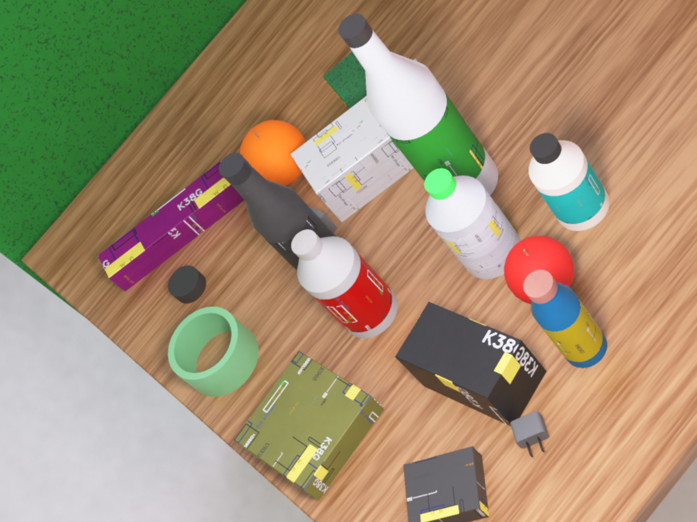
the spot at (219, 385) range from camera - 5.5 ft.
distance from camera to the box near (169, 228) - 6 ft.
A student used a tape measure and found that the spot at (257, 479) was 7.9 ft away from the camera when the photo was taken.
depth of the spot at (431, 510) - 4.9 ft.
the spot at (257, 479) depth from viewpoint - 7.9 ft.
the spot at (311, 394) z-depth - 5.3 ft.
